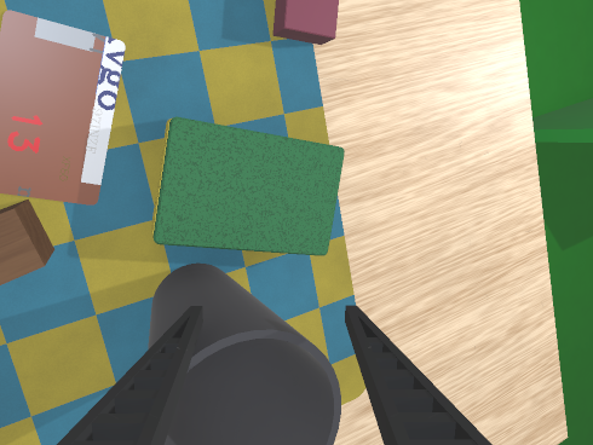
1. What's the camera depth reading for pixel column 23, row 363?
Around 21 cm
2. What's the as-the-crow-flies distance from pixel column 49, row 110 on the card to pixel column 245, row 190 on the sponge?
Around 10.4 cm
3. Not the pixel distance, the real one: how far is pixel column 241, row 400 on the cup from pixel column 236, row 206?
Around 9.2 cm
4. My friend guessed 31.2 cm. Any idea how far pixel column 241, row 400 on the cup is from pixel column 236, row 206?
Around 9.2 cm
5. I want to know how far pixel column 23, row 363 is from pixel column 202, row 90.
Around 17 cm
